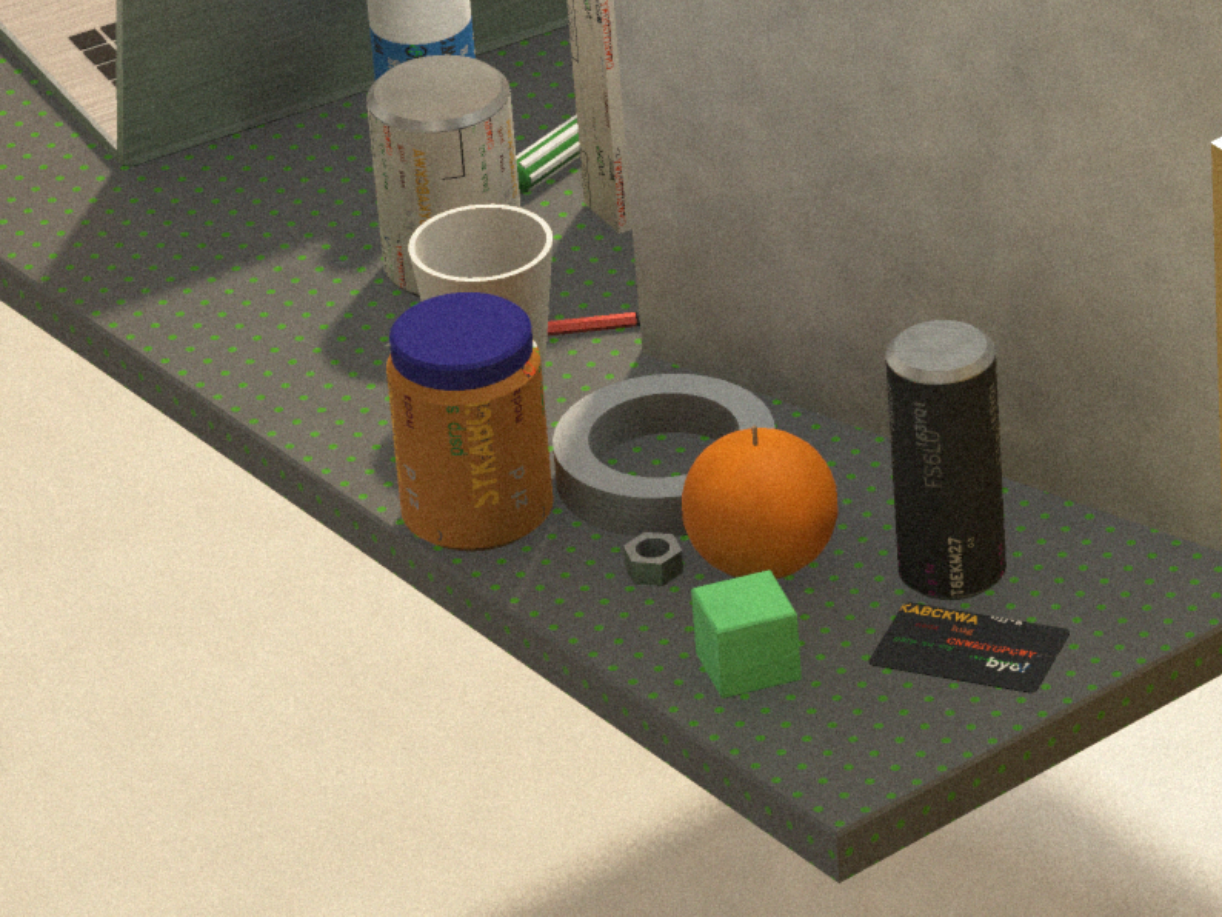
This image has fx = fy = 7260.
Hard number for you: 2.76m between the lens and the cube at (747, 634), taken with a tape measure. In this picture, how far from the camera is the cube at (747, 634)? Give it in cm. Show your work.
Depth ≈ 276.0 cm (from the question)
Answer: 276.0 cm
